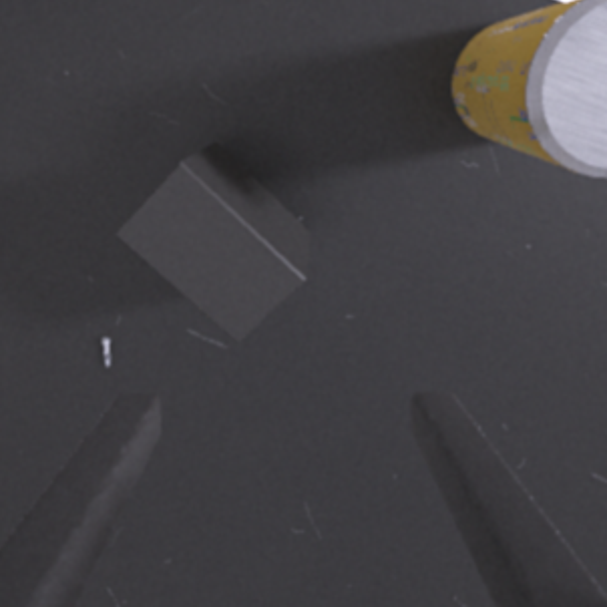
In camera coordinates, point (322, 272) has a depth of 333 millimeters.
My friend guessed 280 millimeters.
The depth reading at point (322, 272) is 333 millimeters.
